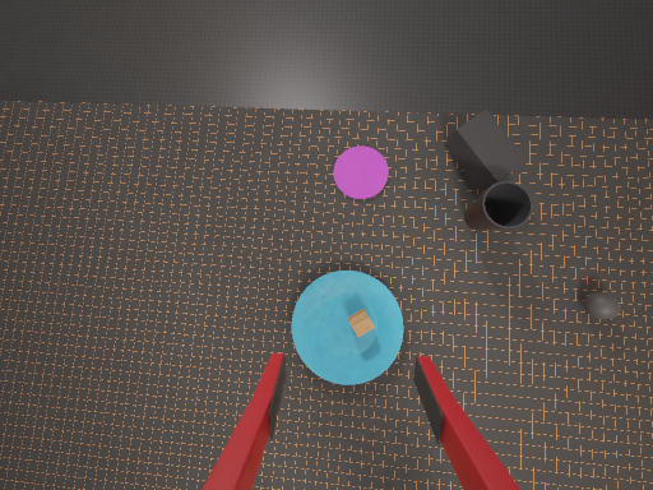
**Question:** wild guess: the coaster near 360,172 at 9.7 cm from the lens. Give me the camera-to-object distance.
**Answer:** 47.7 cm

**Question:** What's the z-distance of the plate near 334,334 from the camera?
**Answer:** 44.9 cm

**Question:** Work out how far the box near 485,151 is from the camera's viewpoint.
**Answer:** 41.8 cm

